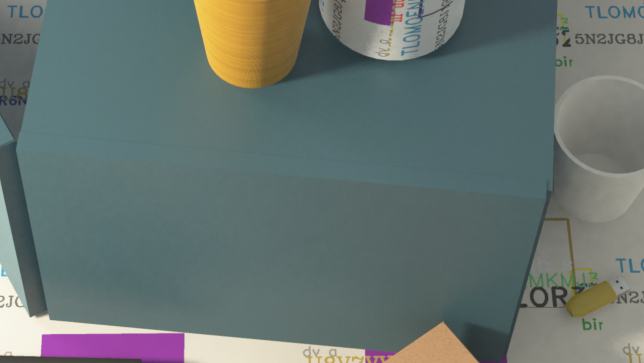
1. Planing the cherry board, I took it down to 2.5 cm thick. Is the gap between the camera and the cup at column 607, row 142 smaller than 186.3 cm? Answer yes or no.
Yes.
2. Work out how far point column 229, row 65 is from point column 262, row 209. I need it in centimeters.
The Euclidean distance from point column 229, row 65 to point column 262, row 209 measures 8.8 cm.
